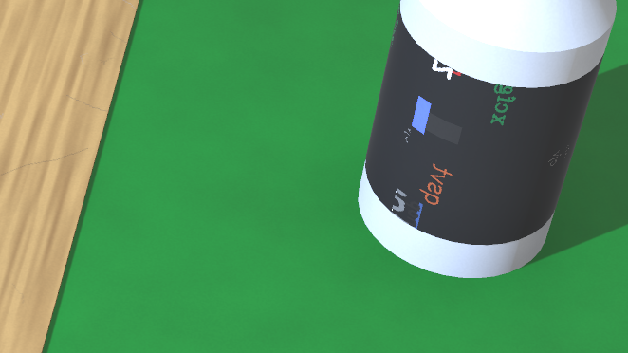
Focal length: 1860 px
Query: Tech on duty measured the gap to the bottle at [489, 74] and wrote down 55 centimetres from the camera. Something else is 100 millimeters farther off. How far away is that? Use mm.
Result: 650 millimeters
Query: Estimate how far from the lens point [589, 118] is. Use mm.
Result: approx. 678 millimeters
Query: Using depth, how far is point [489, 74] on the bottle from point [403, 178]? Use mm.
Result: approx. 56 millimeters
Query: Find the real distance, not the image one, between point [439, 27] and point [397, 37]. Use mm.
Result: approx. 28 millimeters
